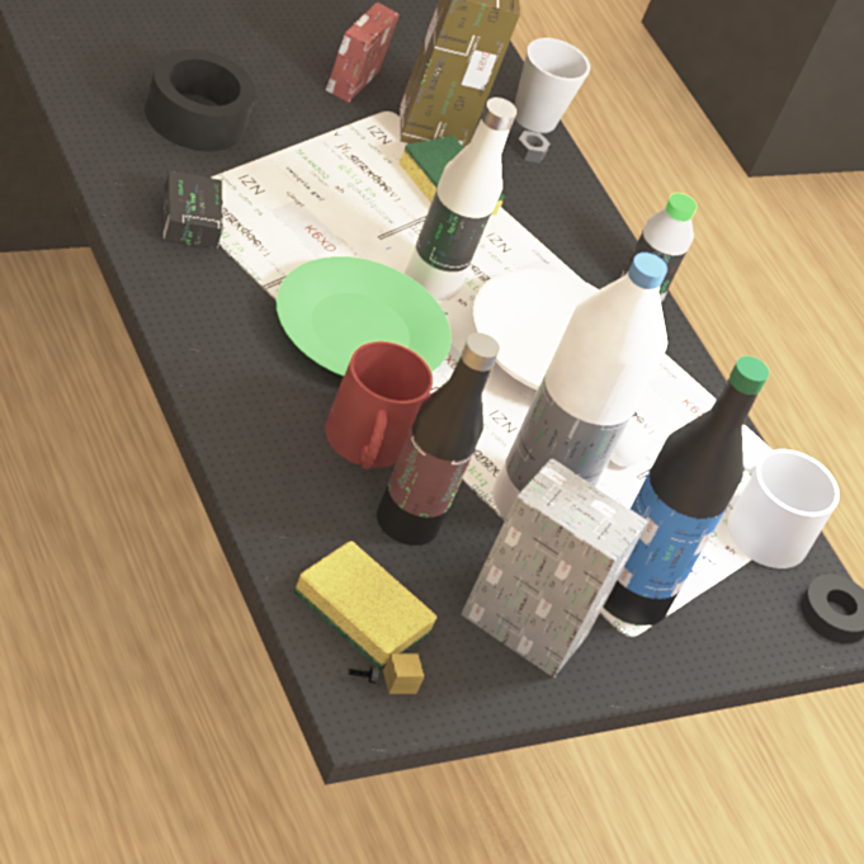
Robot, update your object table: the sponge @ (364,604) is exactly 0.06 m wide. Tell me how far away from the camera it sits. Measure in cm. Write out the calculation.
Real size = 6.0 cm (as stated)
Edges: (338, 633), (390, 575)
Size in pixels = sqrt((390 - 338)^2 + (633 - 575)^2) = 78 px
Focal length ≈ 2400 px
Distance = focal length * real size / size in pixels = 2400 * 6.0 / 78 = 184.6 cm
